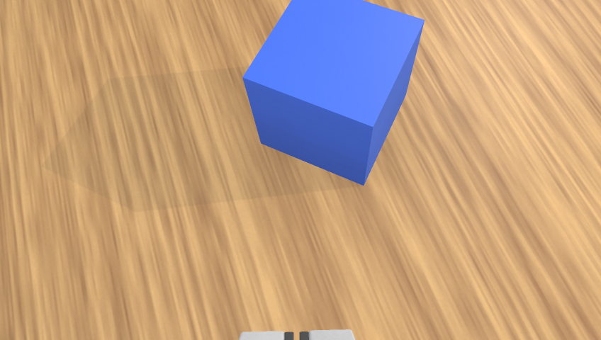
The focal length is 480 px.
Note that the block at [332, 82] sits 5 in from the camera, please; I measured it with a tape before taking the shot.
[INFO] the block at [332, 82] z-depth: 5 in.
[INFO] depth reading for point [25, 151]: 7 in.
